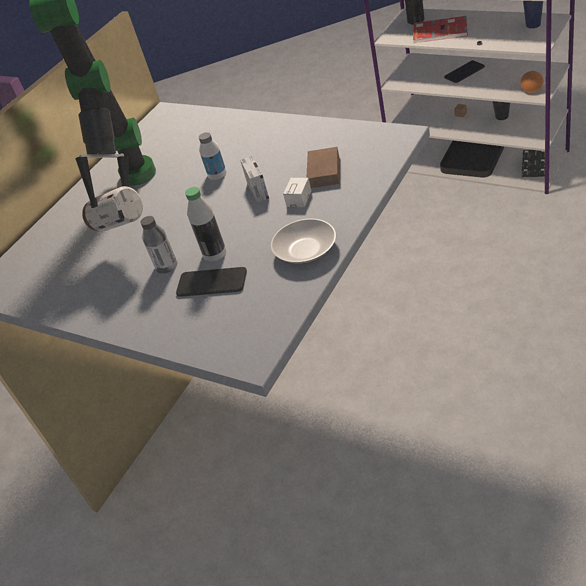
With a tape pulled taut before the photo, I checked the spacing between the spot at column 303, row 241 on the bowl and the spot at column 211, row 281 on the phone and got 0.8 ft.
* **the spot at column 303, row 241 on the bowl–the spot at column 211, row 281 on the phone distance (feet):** 0.8
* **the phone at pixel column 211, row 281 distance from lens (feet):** 6.2
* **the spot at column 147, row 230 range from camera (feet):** 6.2
